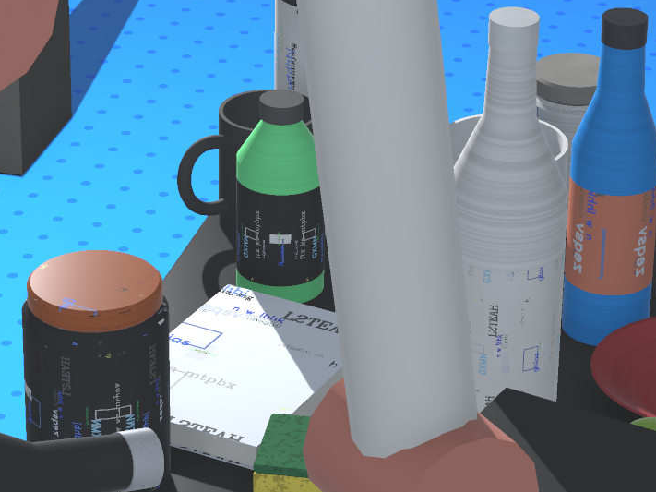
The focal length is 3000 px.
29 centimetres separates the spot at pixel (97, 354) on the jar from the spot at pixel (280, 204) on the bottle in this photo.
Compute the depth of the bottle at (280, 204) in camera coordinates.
Roughly 205 centimetres

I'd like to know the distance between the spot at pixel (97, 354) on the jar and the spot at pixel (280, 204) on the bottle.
29 centimetres

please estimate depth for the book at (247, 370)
Roughly 197 centimetres

